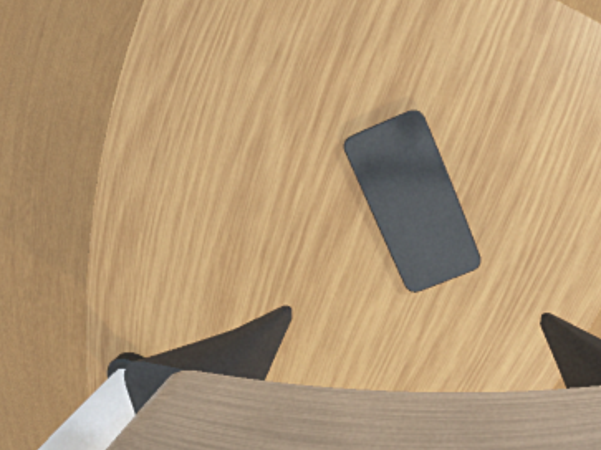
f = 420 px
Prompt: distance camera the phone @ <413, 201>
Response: 34.6cm.

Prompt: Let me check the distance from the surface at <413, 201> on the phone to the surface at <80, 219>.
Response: 127.2cm.

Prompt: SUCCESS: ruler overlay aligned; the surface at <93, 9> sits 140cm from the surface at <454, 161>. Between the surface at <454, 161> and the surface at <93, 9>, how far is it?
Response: 140cm.

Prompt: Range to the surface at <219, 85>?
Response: 40.8cm.

